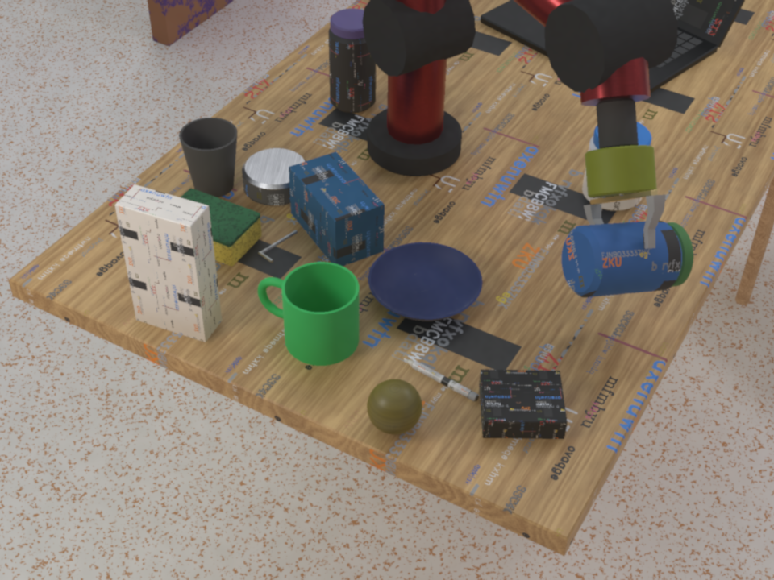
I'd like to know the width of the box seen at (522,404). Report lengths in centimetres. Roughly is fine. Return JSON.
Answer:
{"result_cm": 9}
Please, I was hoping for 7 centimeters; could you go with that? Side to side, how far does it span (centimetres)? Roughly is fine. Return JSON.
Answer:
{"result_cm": 9}
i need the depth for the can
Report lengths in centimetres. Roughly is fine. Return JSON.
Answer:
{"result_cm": 144}
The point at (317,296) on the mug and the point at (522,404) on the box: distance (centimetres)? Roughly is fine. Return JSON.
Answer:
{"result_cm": 27}
